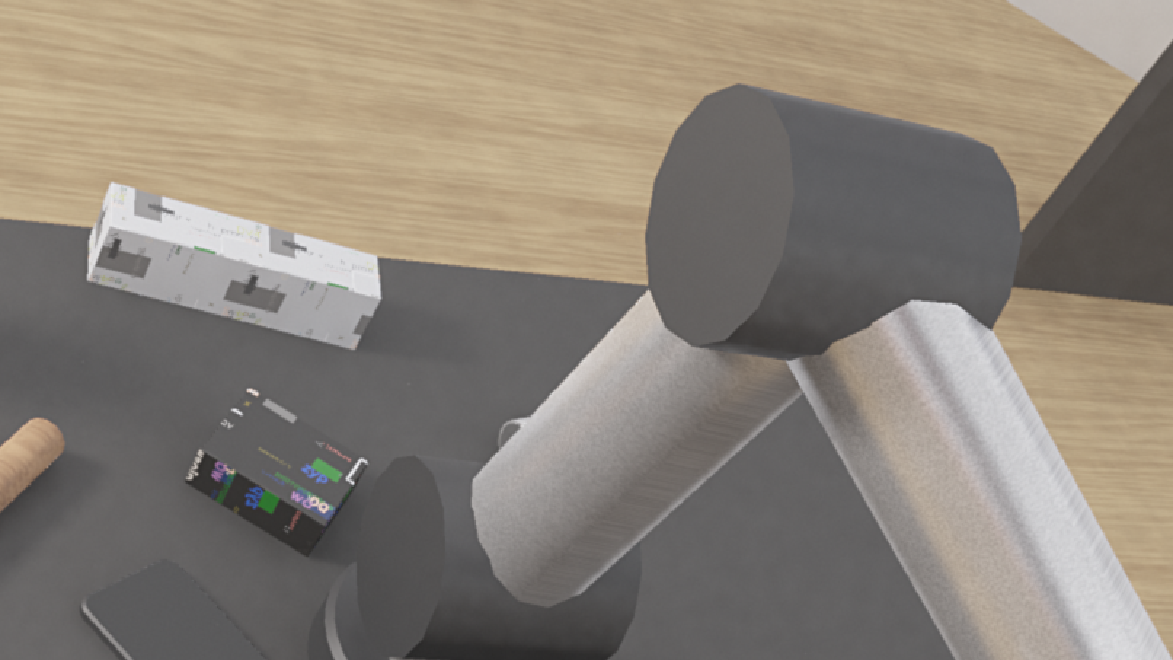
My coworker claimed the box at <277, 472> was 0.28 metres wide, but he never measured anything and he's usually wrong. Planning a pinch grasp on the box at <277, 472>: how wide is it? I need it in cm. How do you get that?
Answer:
Distance ≈ 119.9 cm
Edges: (214, 433), (338, 509)
Span in the image = √((338 - 214)² + (509 - 433)²) = 145 px
Focal length ≈ 2090 px
Actual span = distance × span in the image / focal length = 119.9 × 145 / 2090 = 8.3 cm
